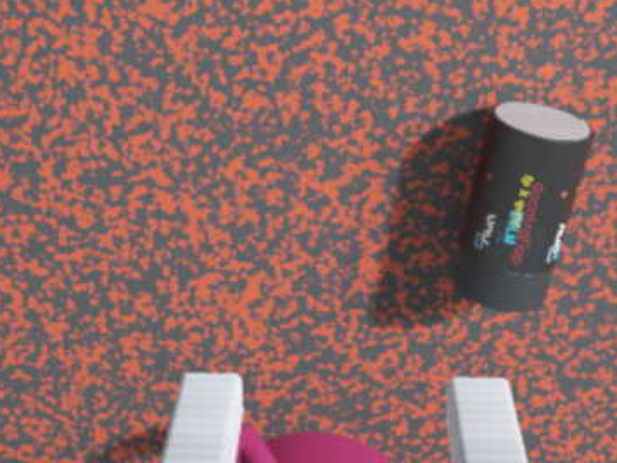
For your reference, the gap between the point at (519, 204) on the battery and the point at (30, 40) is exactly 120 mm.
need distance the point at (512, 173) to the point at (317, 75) Straight line: 52 mm.
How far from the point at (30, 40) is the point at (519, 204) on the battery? I get 120 mm.
